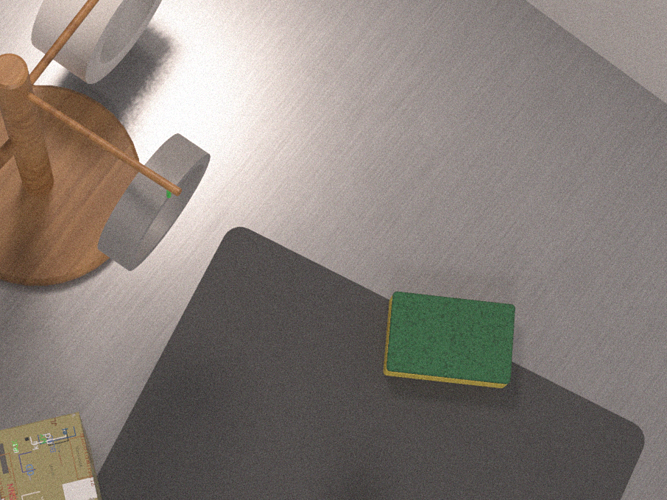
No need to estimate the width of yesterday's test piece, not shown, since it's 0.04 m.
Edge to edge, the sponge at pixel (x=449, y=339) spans 0.06 m.
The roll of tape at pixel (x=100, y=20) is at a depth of 1.21 m.
